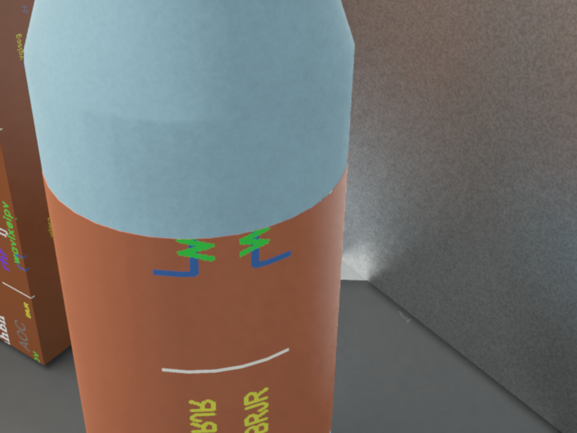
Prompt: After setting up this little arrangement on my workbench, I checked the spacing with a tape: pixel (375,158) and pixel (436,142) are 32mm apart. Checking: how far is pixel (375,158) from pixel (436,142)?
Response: 32mm

